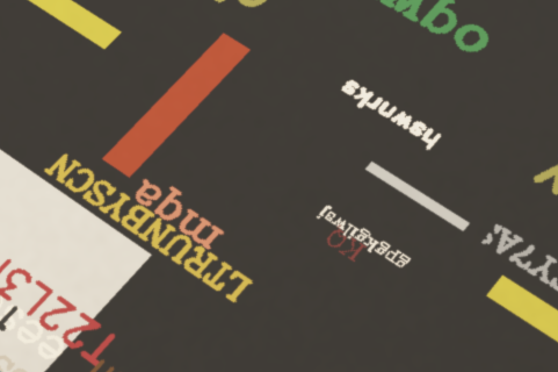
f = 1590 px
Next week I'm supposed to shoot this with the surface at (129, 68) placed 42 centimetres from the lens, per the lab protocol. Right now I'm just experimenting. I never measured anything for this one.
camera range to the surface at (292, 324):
33 centimetres.
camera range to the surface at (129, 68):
37 centimetres.
